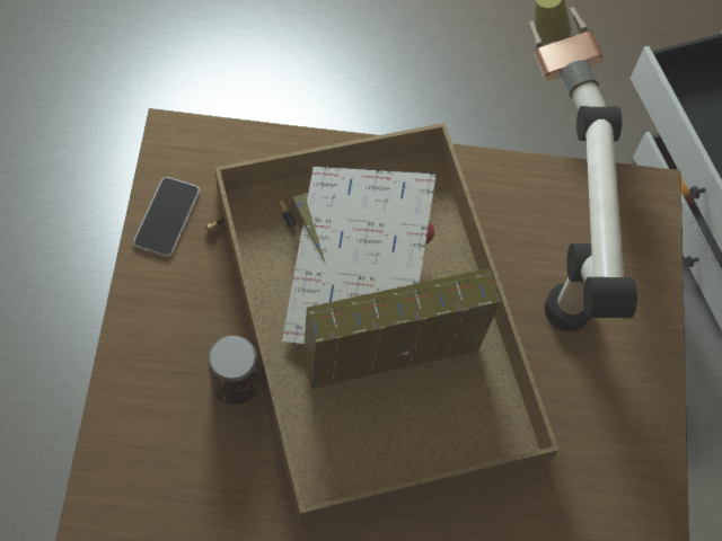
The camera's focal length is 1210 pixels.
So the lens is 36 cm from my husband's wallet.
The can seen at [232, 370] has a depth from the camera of 181 cm.
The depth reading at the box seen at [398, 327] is 176 cm.
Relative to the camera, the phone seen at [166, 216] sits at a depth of 203 cm.
